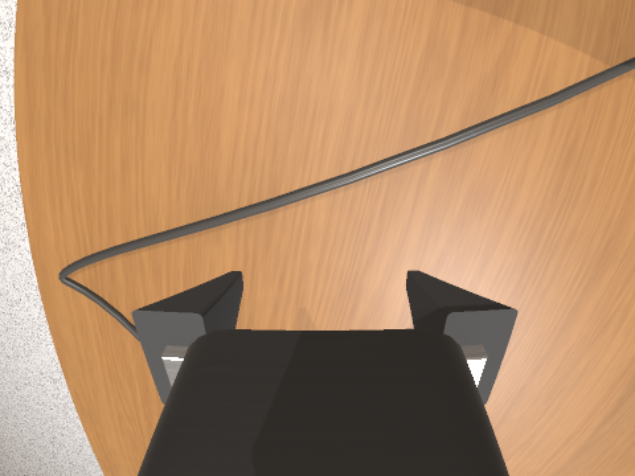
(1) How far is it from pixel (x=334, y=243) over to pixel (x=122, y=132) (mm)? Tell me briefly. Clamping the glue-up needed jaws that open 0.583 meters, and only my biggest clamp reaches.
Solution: It comes to 141 mm.
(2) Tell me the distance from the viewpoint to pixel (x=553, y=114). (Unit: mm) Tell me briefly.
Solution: Somewhere near 187 mm.
